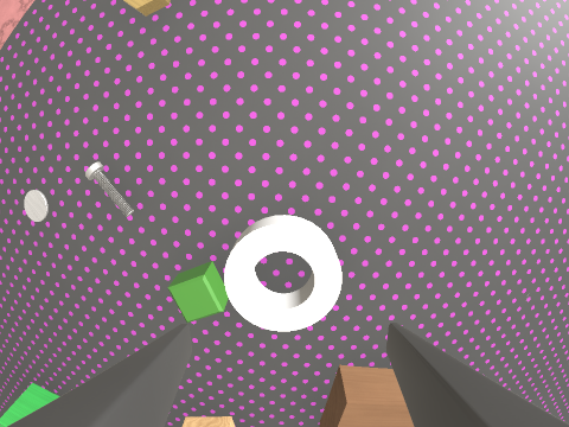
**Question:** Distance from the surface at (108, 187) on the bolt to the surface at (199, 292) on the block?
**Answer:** 76 mm.

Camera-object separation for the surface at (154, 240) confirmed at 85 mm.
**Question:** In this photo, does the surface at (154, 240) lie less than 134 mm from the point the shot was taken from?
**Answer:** Yes.

